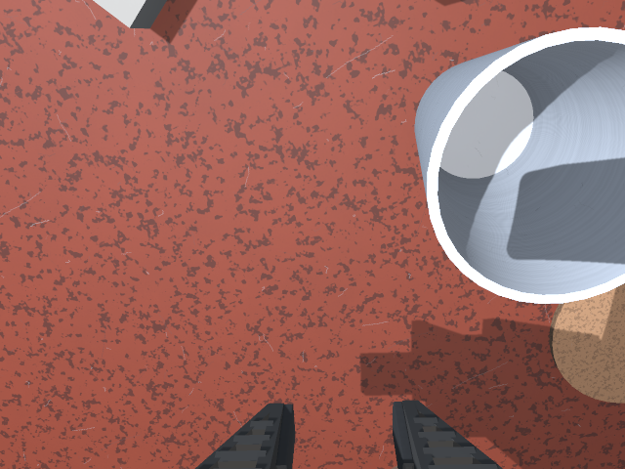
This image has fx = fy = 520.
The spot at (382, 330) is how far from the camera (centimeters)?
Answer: 26.5 cm.
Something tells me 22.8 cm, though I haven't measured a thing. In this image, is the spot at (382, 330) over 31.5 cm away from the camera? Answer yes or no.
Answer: No.
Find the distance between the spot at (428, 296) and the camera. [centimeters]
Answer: 25.7 cm.
